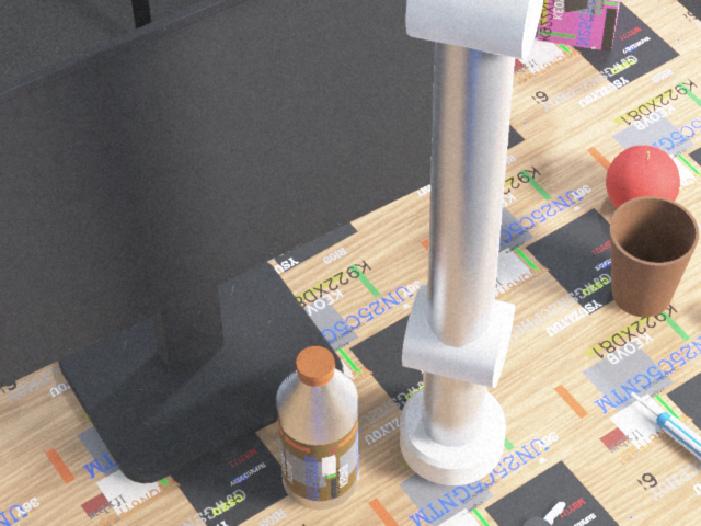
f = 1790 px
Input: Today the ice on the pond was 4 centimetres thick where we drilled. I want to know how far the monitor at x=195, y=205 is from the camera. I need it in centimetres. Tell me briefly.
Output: Looks like 143 centimetres.
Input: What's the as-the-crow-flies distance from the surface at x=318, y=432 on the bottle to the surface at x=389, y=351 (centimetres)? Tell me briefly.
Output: approx 21 centimetres
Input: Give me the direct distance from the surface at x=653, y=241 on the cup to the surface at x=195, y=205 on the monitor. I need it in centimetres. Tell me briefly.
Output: About 46 centimetres.
